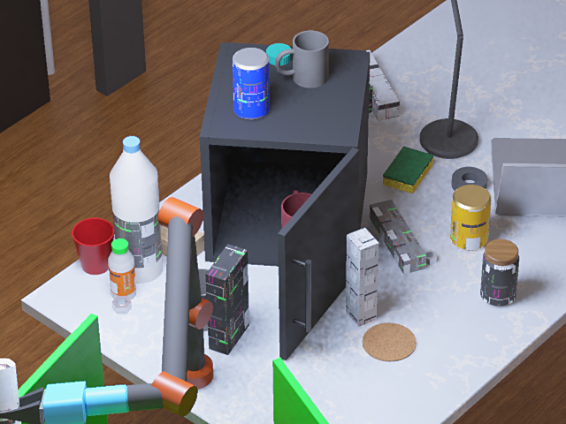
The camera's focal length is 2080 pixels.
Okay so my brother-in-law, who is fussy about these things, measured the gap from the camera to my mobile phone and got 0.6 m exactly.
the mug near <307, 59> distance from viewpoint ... 3.86 m
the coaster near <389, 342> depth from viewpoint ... 3.82 m
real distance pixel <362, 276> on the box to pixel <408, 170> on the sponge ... 0.44 m
